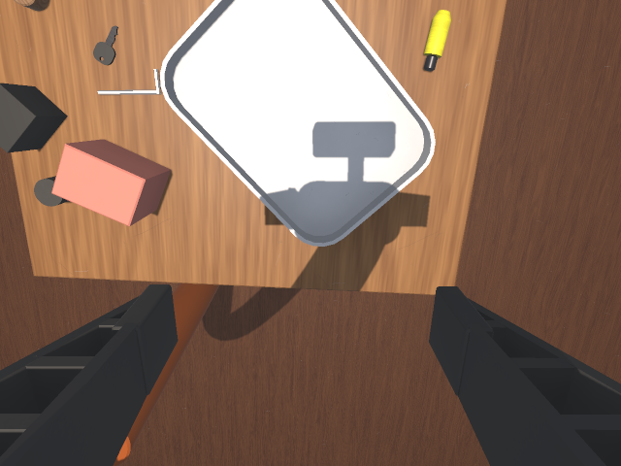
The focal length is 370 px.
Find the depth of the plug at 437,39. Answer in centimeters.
~36.3 cm

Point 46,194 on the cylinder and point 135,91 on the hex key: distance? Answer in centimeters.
~14.4 cm

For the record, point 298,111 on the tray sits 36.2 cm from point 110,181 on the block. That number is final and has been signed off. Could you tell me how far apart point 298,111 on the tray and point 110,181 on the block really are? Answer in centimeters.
36.2 cm

